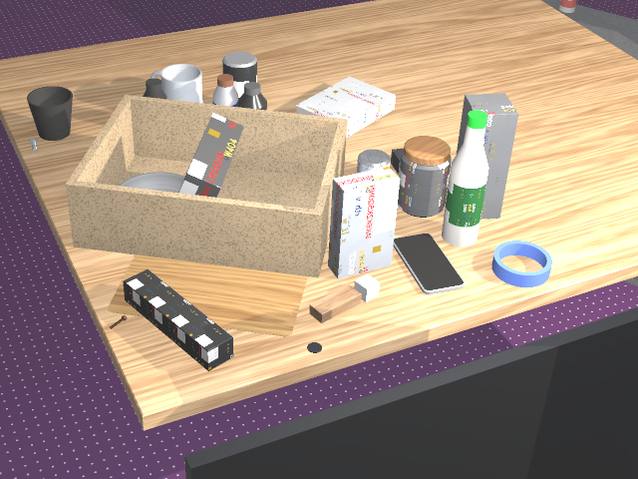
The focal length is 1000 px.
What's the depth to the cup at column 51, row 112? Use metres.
1.82
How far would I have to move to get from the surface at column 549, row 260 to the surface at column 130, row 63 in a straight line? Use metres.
1.04
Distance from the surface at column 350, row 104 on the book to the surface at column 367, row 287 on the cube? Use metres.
0.57
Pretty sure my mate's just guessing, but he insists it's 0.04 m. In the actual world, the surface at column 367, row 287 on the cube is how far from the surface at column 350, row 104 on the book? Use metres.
0.57
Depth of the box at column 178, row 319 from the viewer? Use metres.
1.41
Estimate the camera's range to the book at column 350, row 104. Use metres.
1.96
